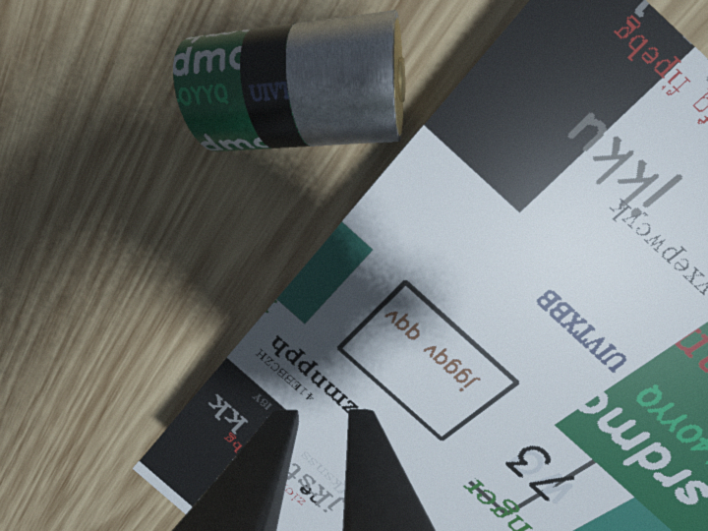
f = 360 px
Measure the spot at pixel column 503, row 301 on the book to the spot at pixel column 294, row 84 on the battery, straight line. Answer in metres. A straight line from the spot at pixel column 503, row 301 on the book to the spot at pixel column 294, row 84 on the battery would be 0.082 meters long.
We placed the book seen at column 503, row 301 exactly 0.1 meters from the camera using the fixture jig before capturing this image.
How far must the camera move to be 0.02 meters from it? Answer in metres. It works out to 0.08 meters.
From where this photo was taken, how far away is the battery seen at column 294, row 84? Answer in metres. The battery seen at column 294, row 84 has a depth from the camera of 0.09 meters.
